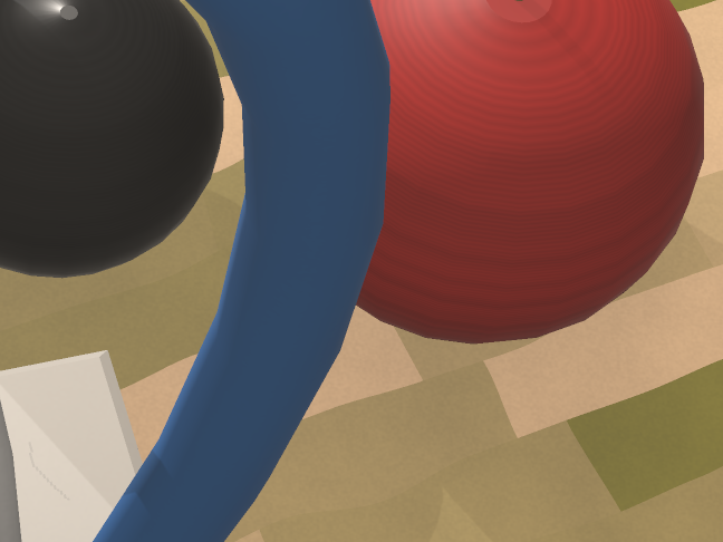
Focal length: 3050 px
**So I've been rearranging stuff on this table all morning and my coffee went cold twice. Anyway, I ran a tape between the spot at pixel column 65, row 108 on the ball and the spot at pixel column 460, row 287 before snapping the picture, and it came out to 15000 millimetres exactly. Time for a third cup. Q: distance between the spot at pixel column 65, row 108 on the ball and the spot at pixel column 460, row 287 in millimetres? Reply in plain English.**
I think there's been a mix-up: it looks like 71 millimetres, not 15000 millimetres.

